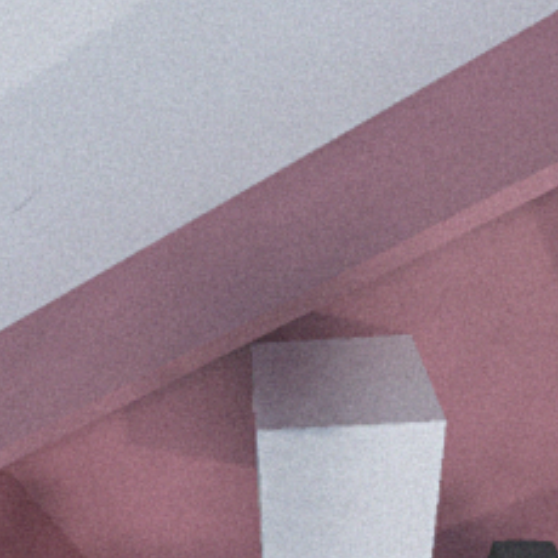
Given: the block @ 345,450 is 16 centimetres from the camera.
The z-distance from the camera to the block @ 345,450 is 16 centimetres.
